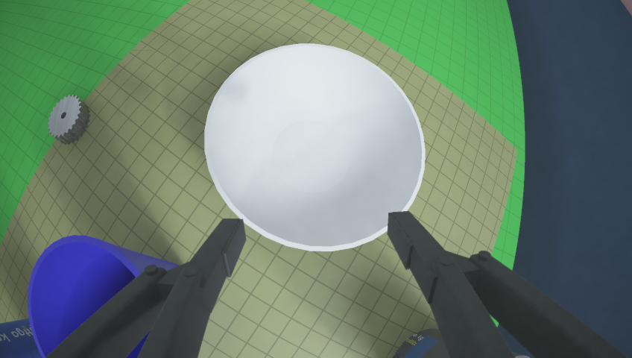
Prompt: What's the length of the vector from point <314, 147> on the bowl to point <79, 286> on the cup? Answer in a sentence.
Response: The distance is about 203 mm.

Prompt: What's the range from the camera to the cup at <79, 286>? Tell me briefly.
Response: Depth: 108 mm.

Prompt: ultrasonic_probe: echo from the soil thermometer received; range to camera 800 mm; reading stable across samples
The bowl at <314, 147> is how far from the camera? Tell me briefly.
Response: 230 mm, roughly.

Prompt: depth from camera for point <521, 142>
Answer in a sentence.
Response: The depth is 294 mm.

